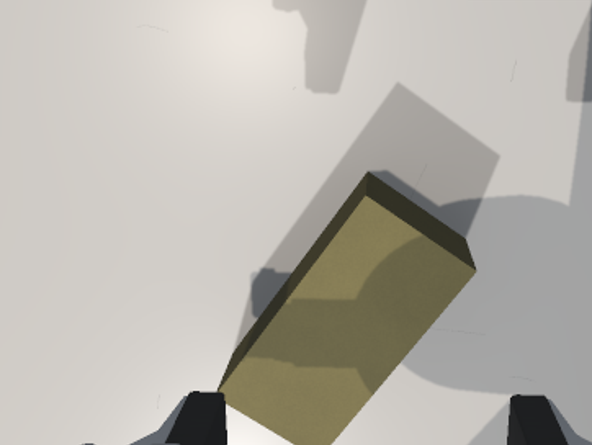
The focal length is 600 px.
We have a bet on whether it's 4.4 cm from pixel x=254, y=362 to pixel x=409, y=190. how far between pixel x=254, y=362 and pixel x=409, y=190 7 cm
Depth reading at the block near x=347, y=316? 17.8 cm
